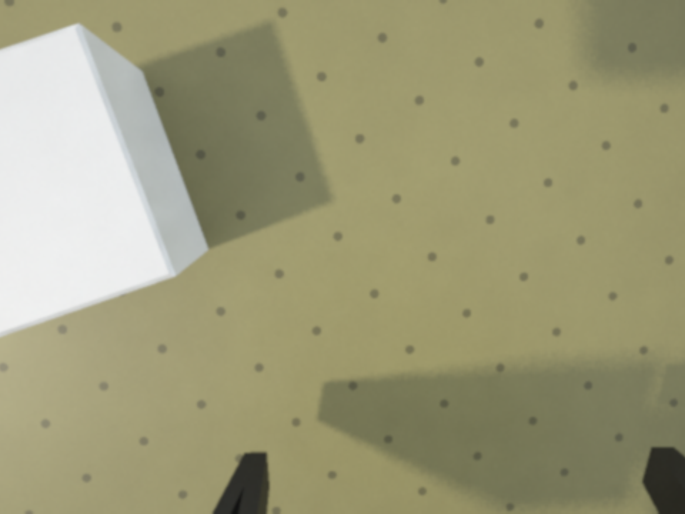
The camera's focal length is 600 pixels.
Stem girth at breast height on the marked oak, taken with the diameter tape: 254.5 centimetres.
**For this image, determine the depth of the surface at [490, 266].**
Measured from the camera, the surface at [490, 266] is 11.8 centimetres away.

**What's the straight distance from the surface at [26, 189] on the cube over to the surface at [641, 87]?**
The segment joining the surface at [26, 189] on the cube and the surface at [641, 87] has a length of 10.8 centimetres.

